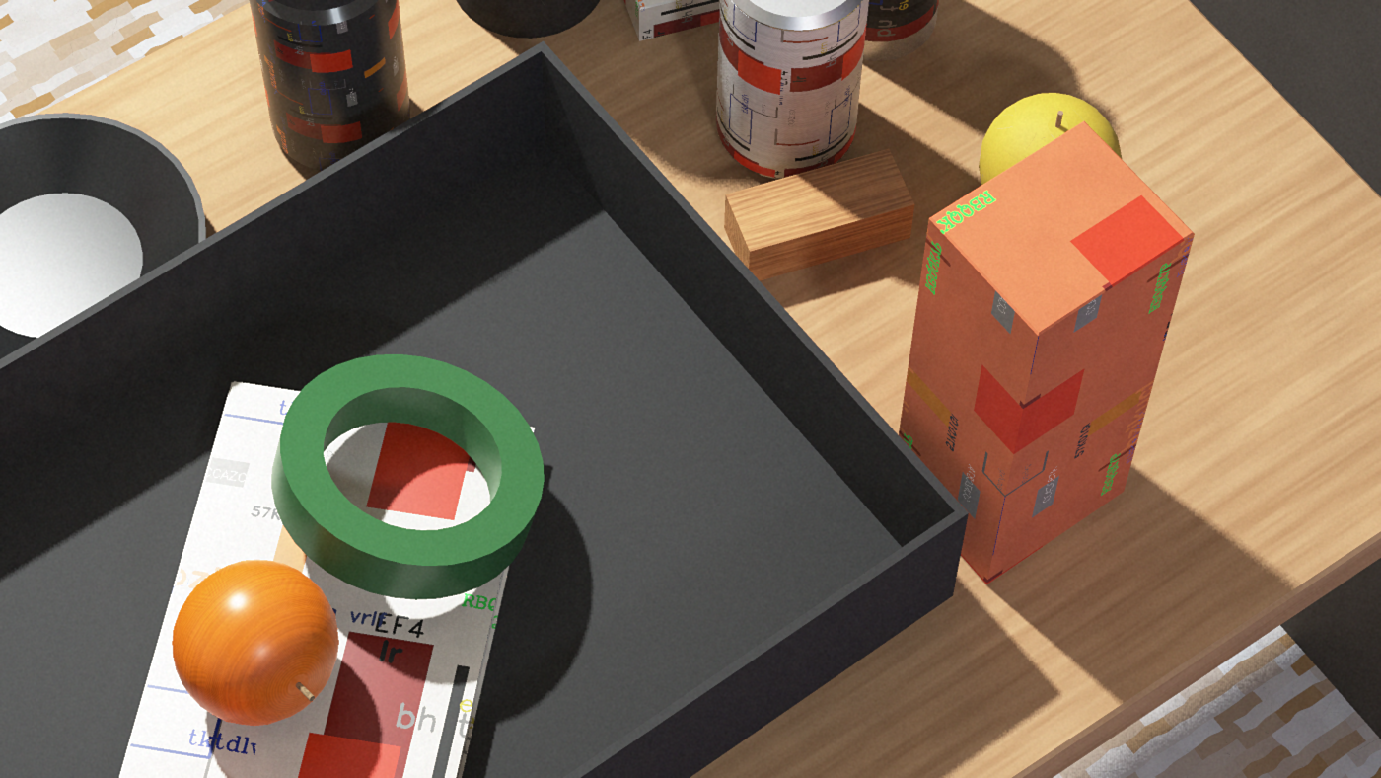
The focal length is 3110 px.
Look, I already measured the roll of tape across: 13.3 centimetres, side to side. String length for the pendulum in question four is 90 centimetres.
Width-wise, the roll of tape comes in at 13.3 centimetres.
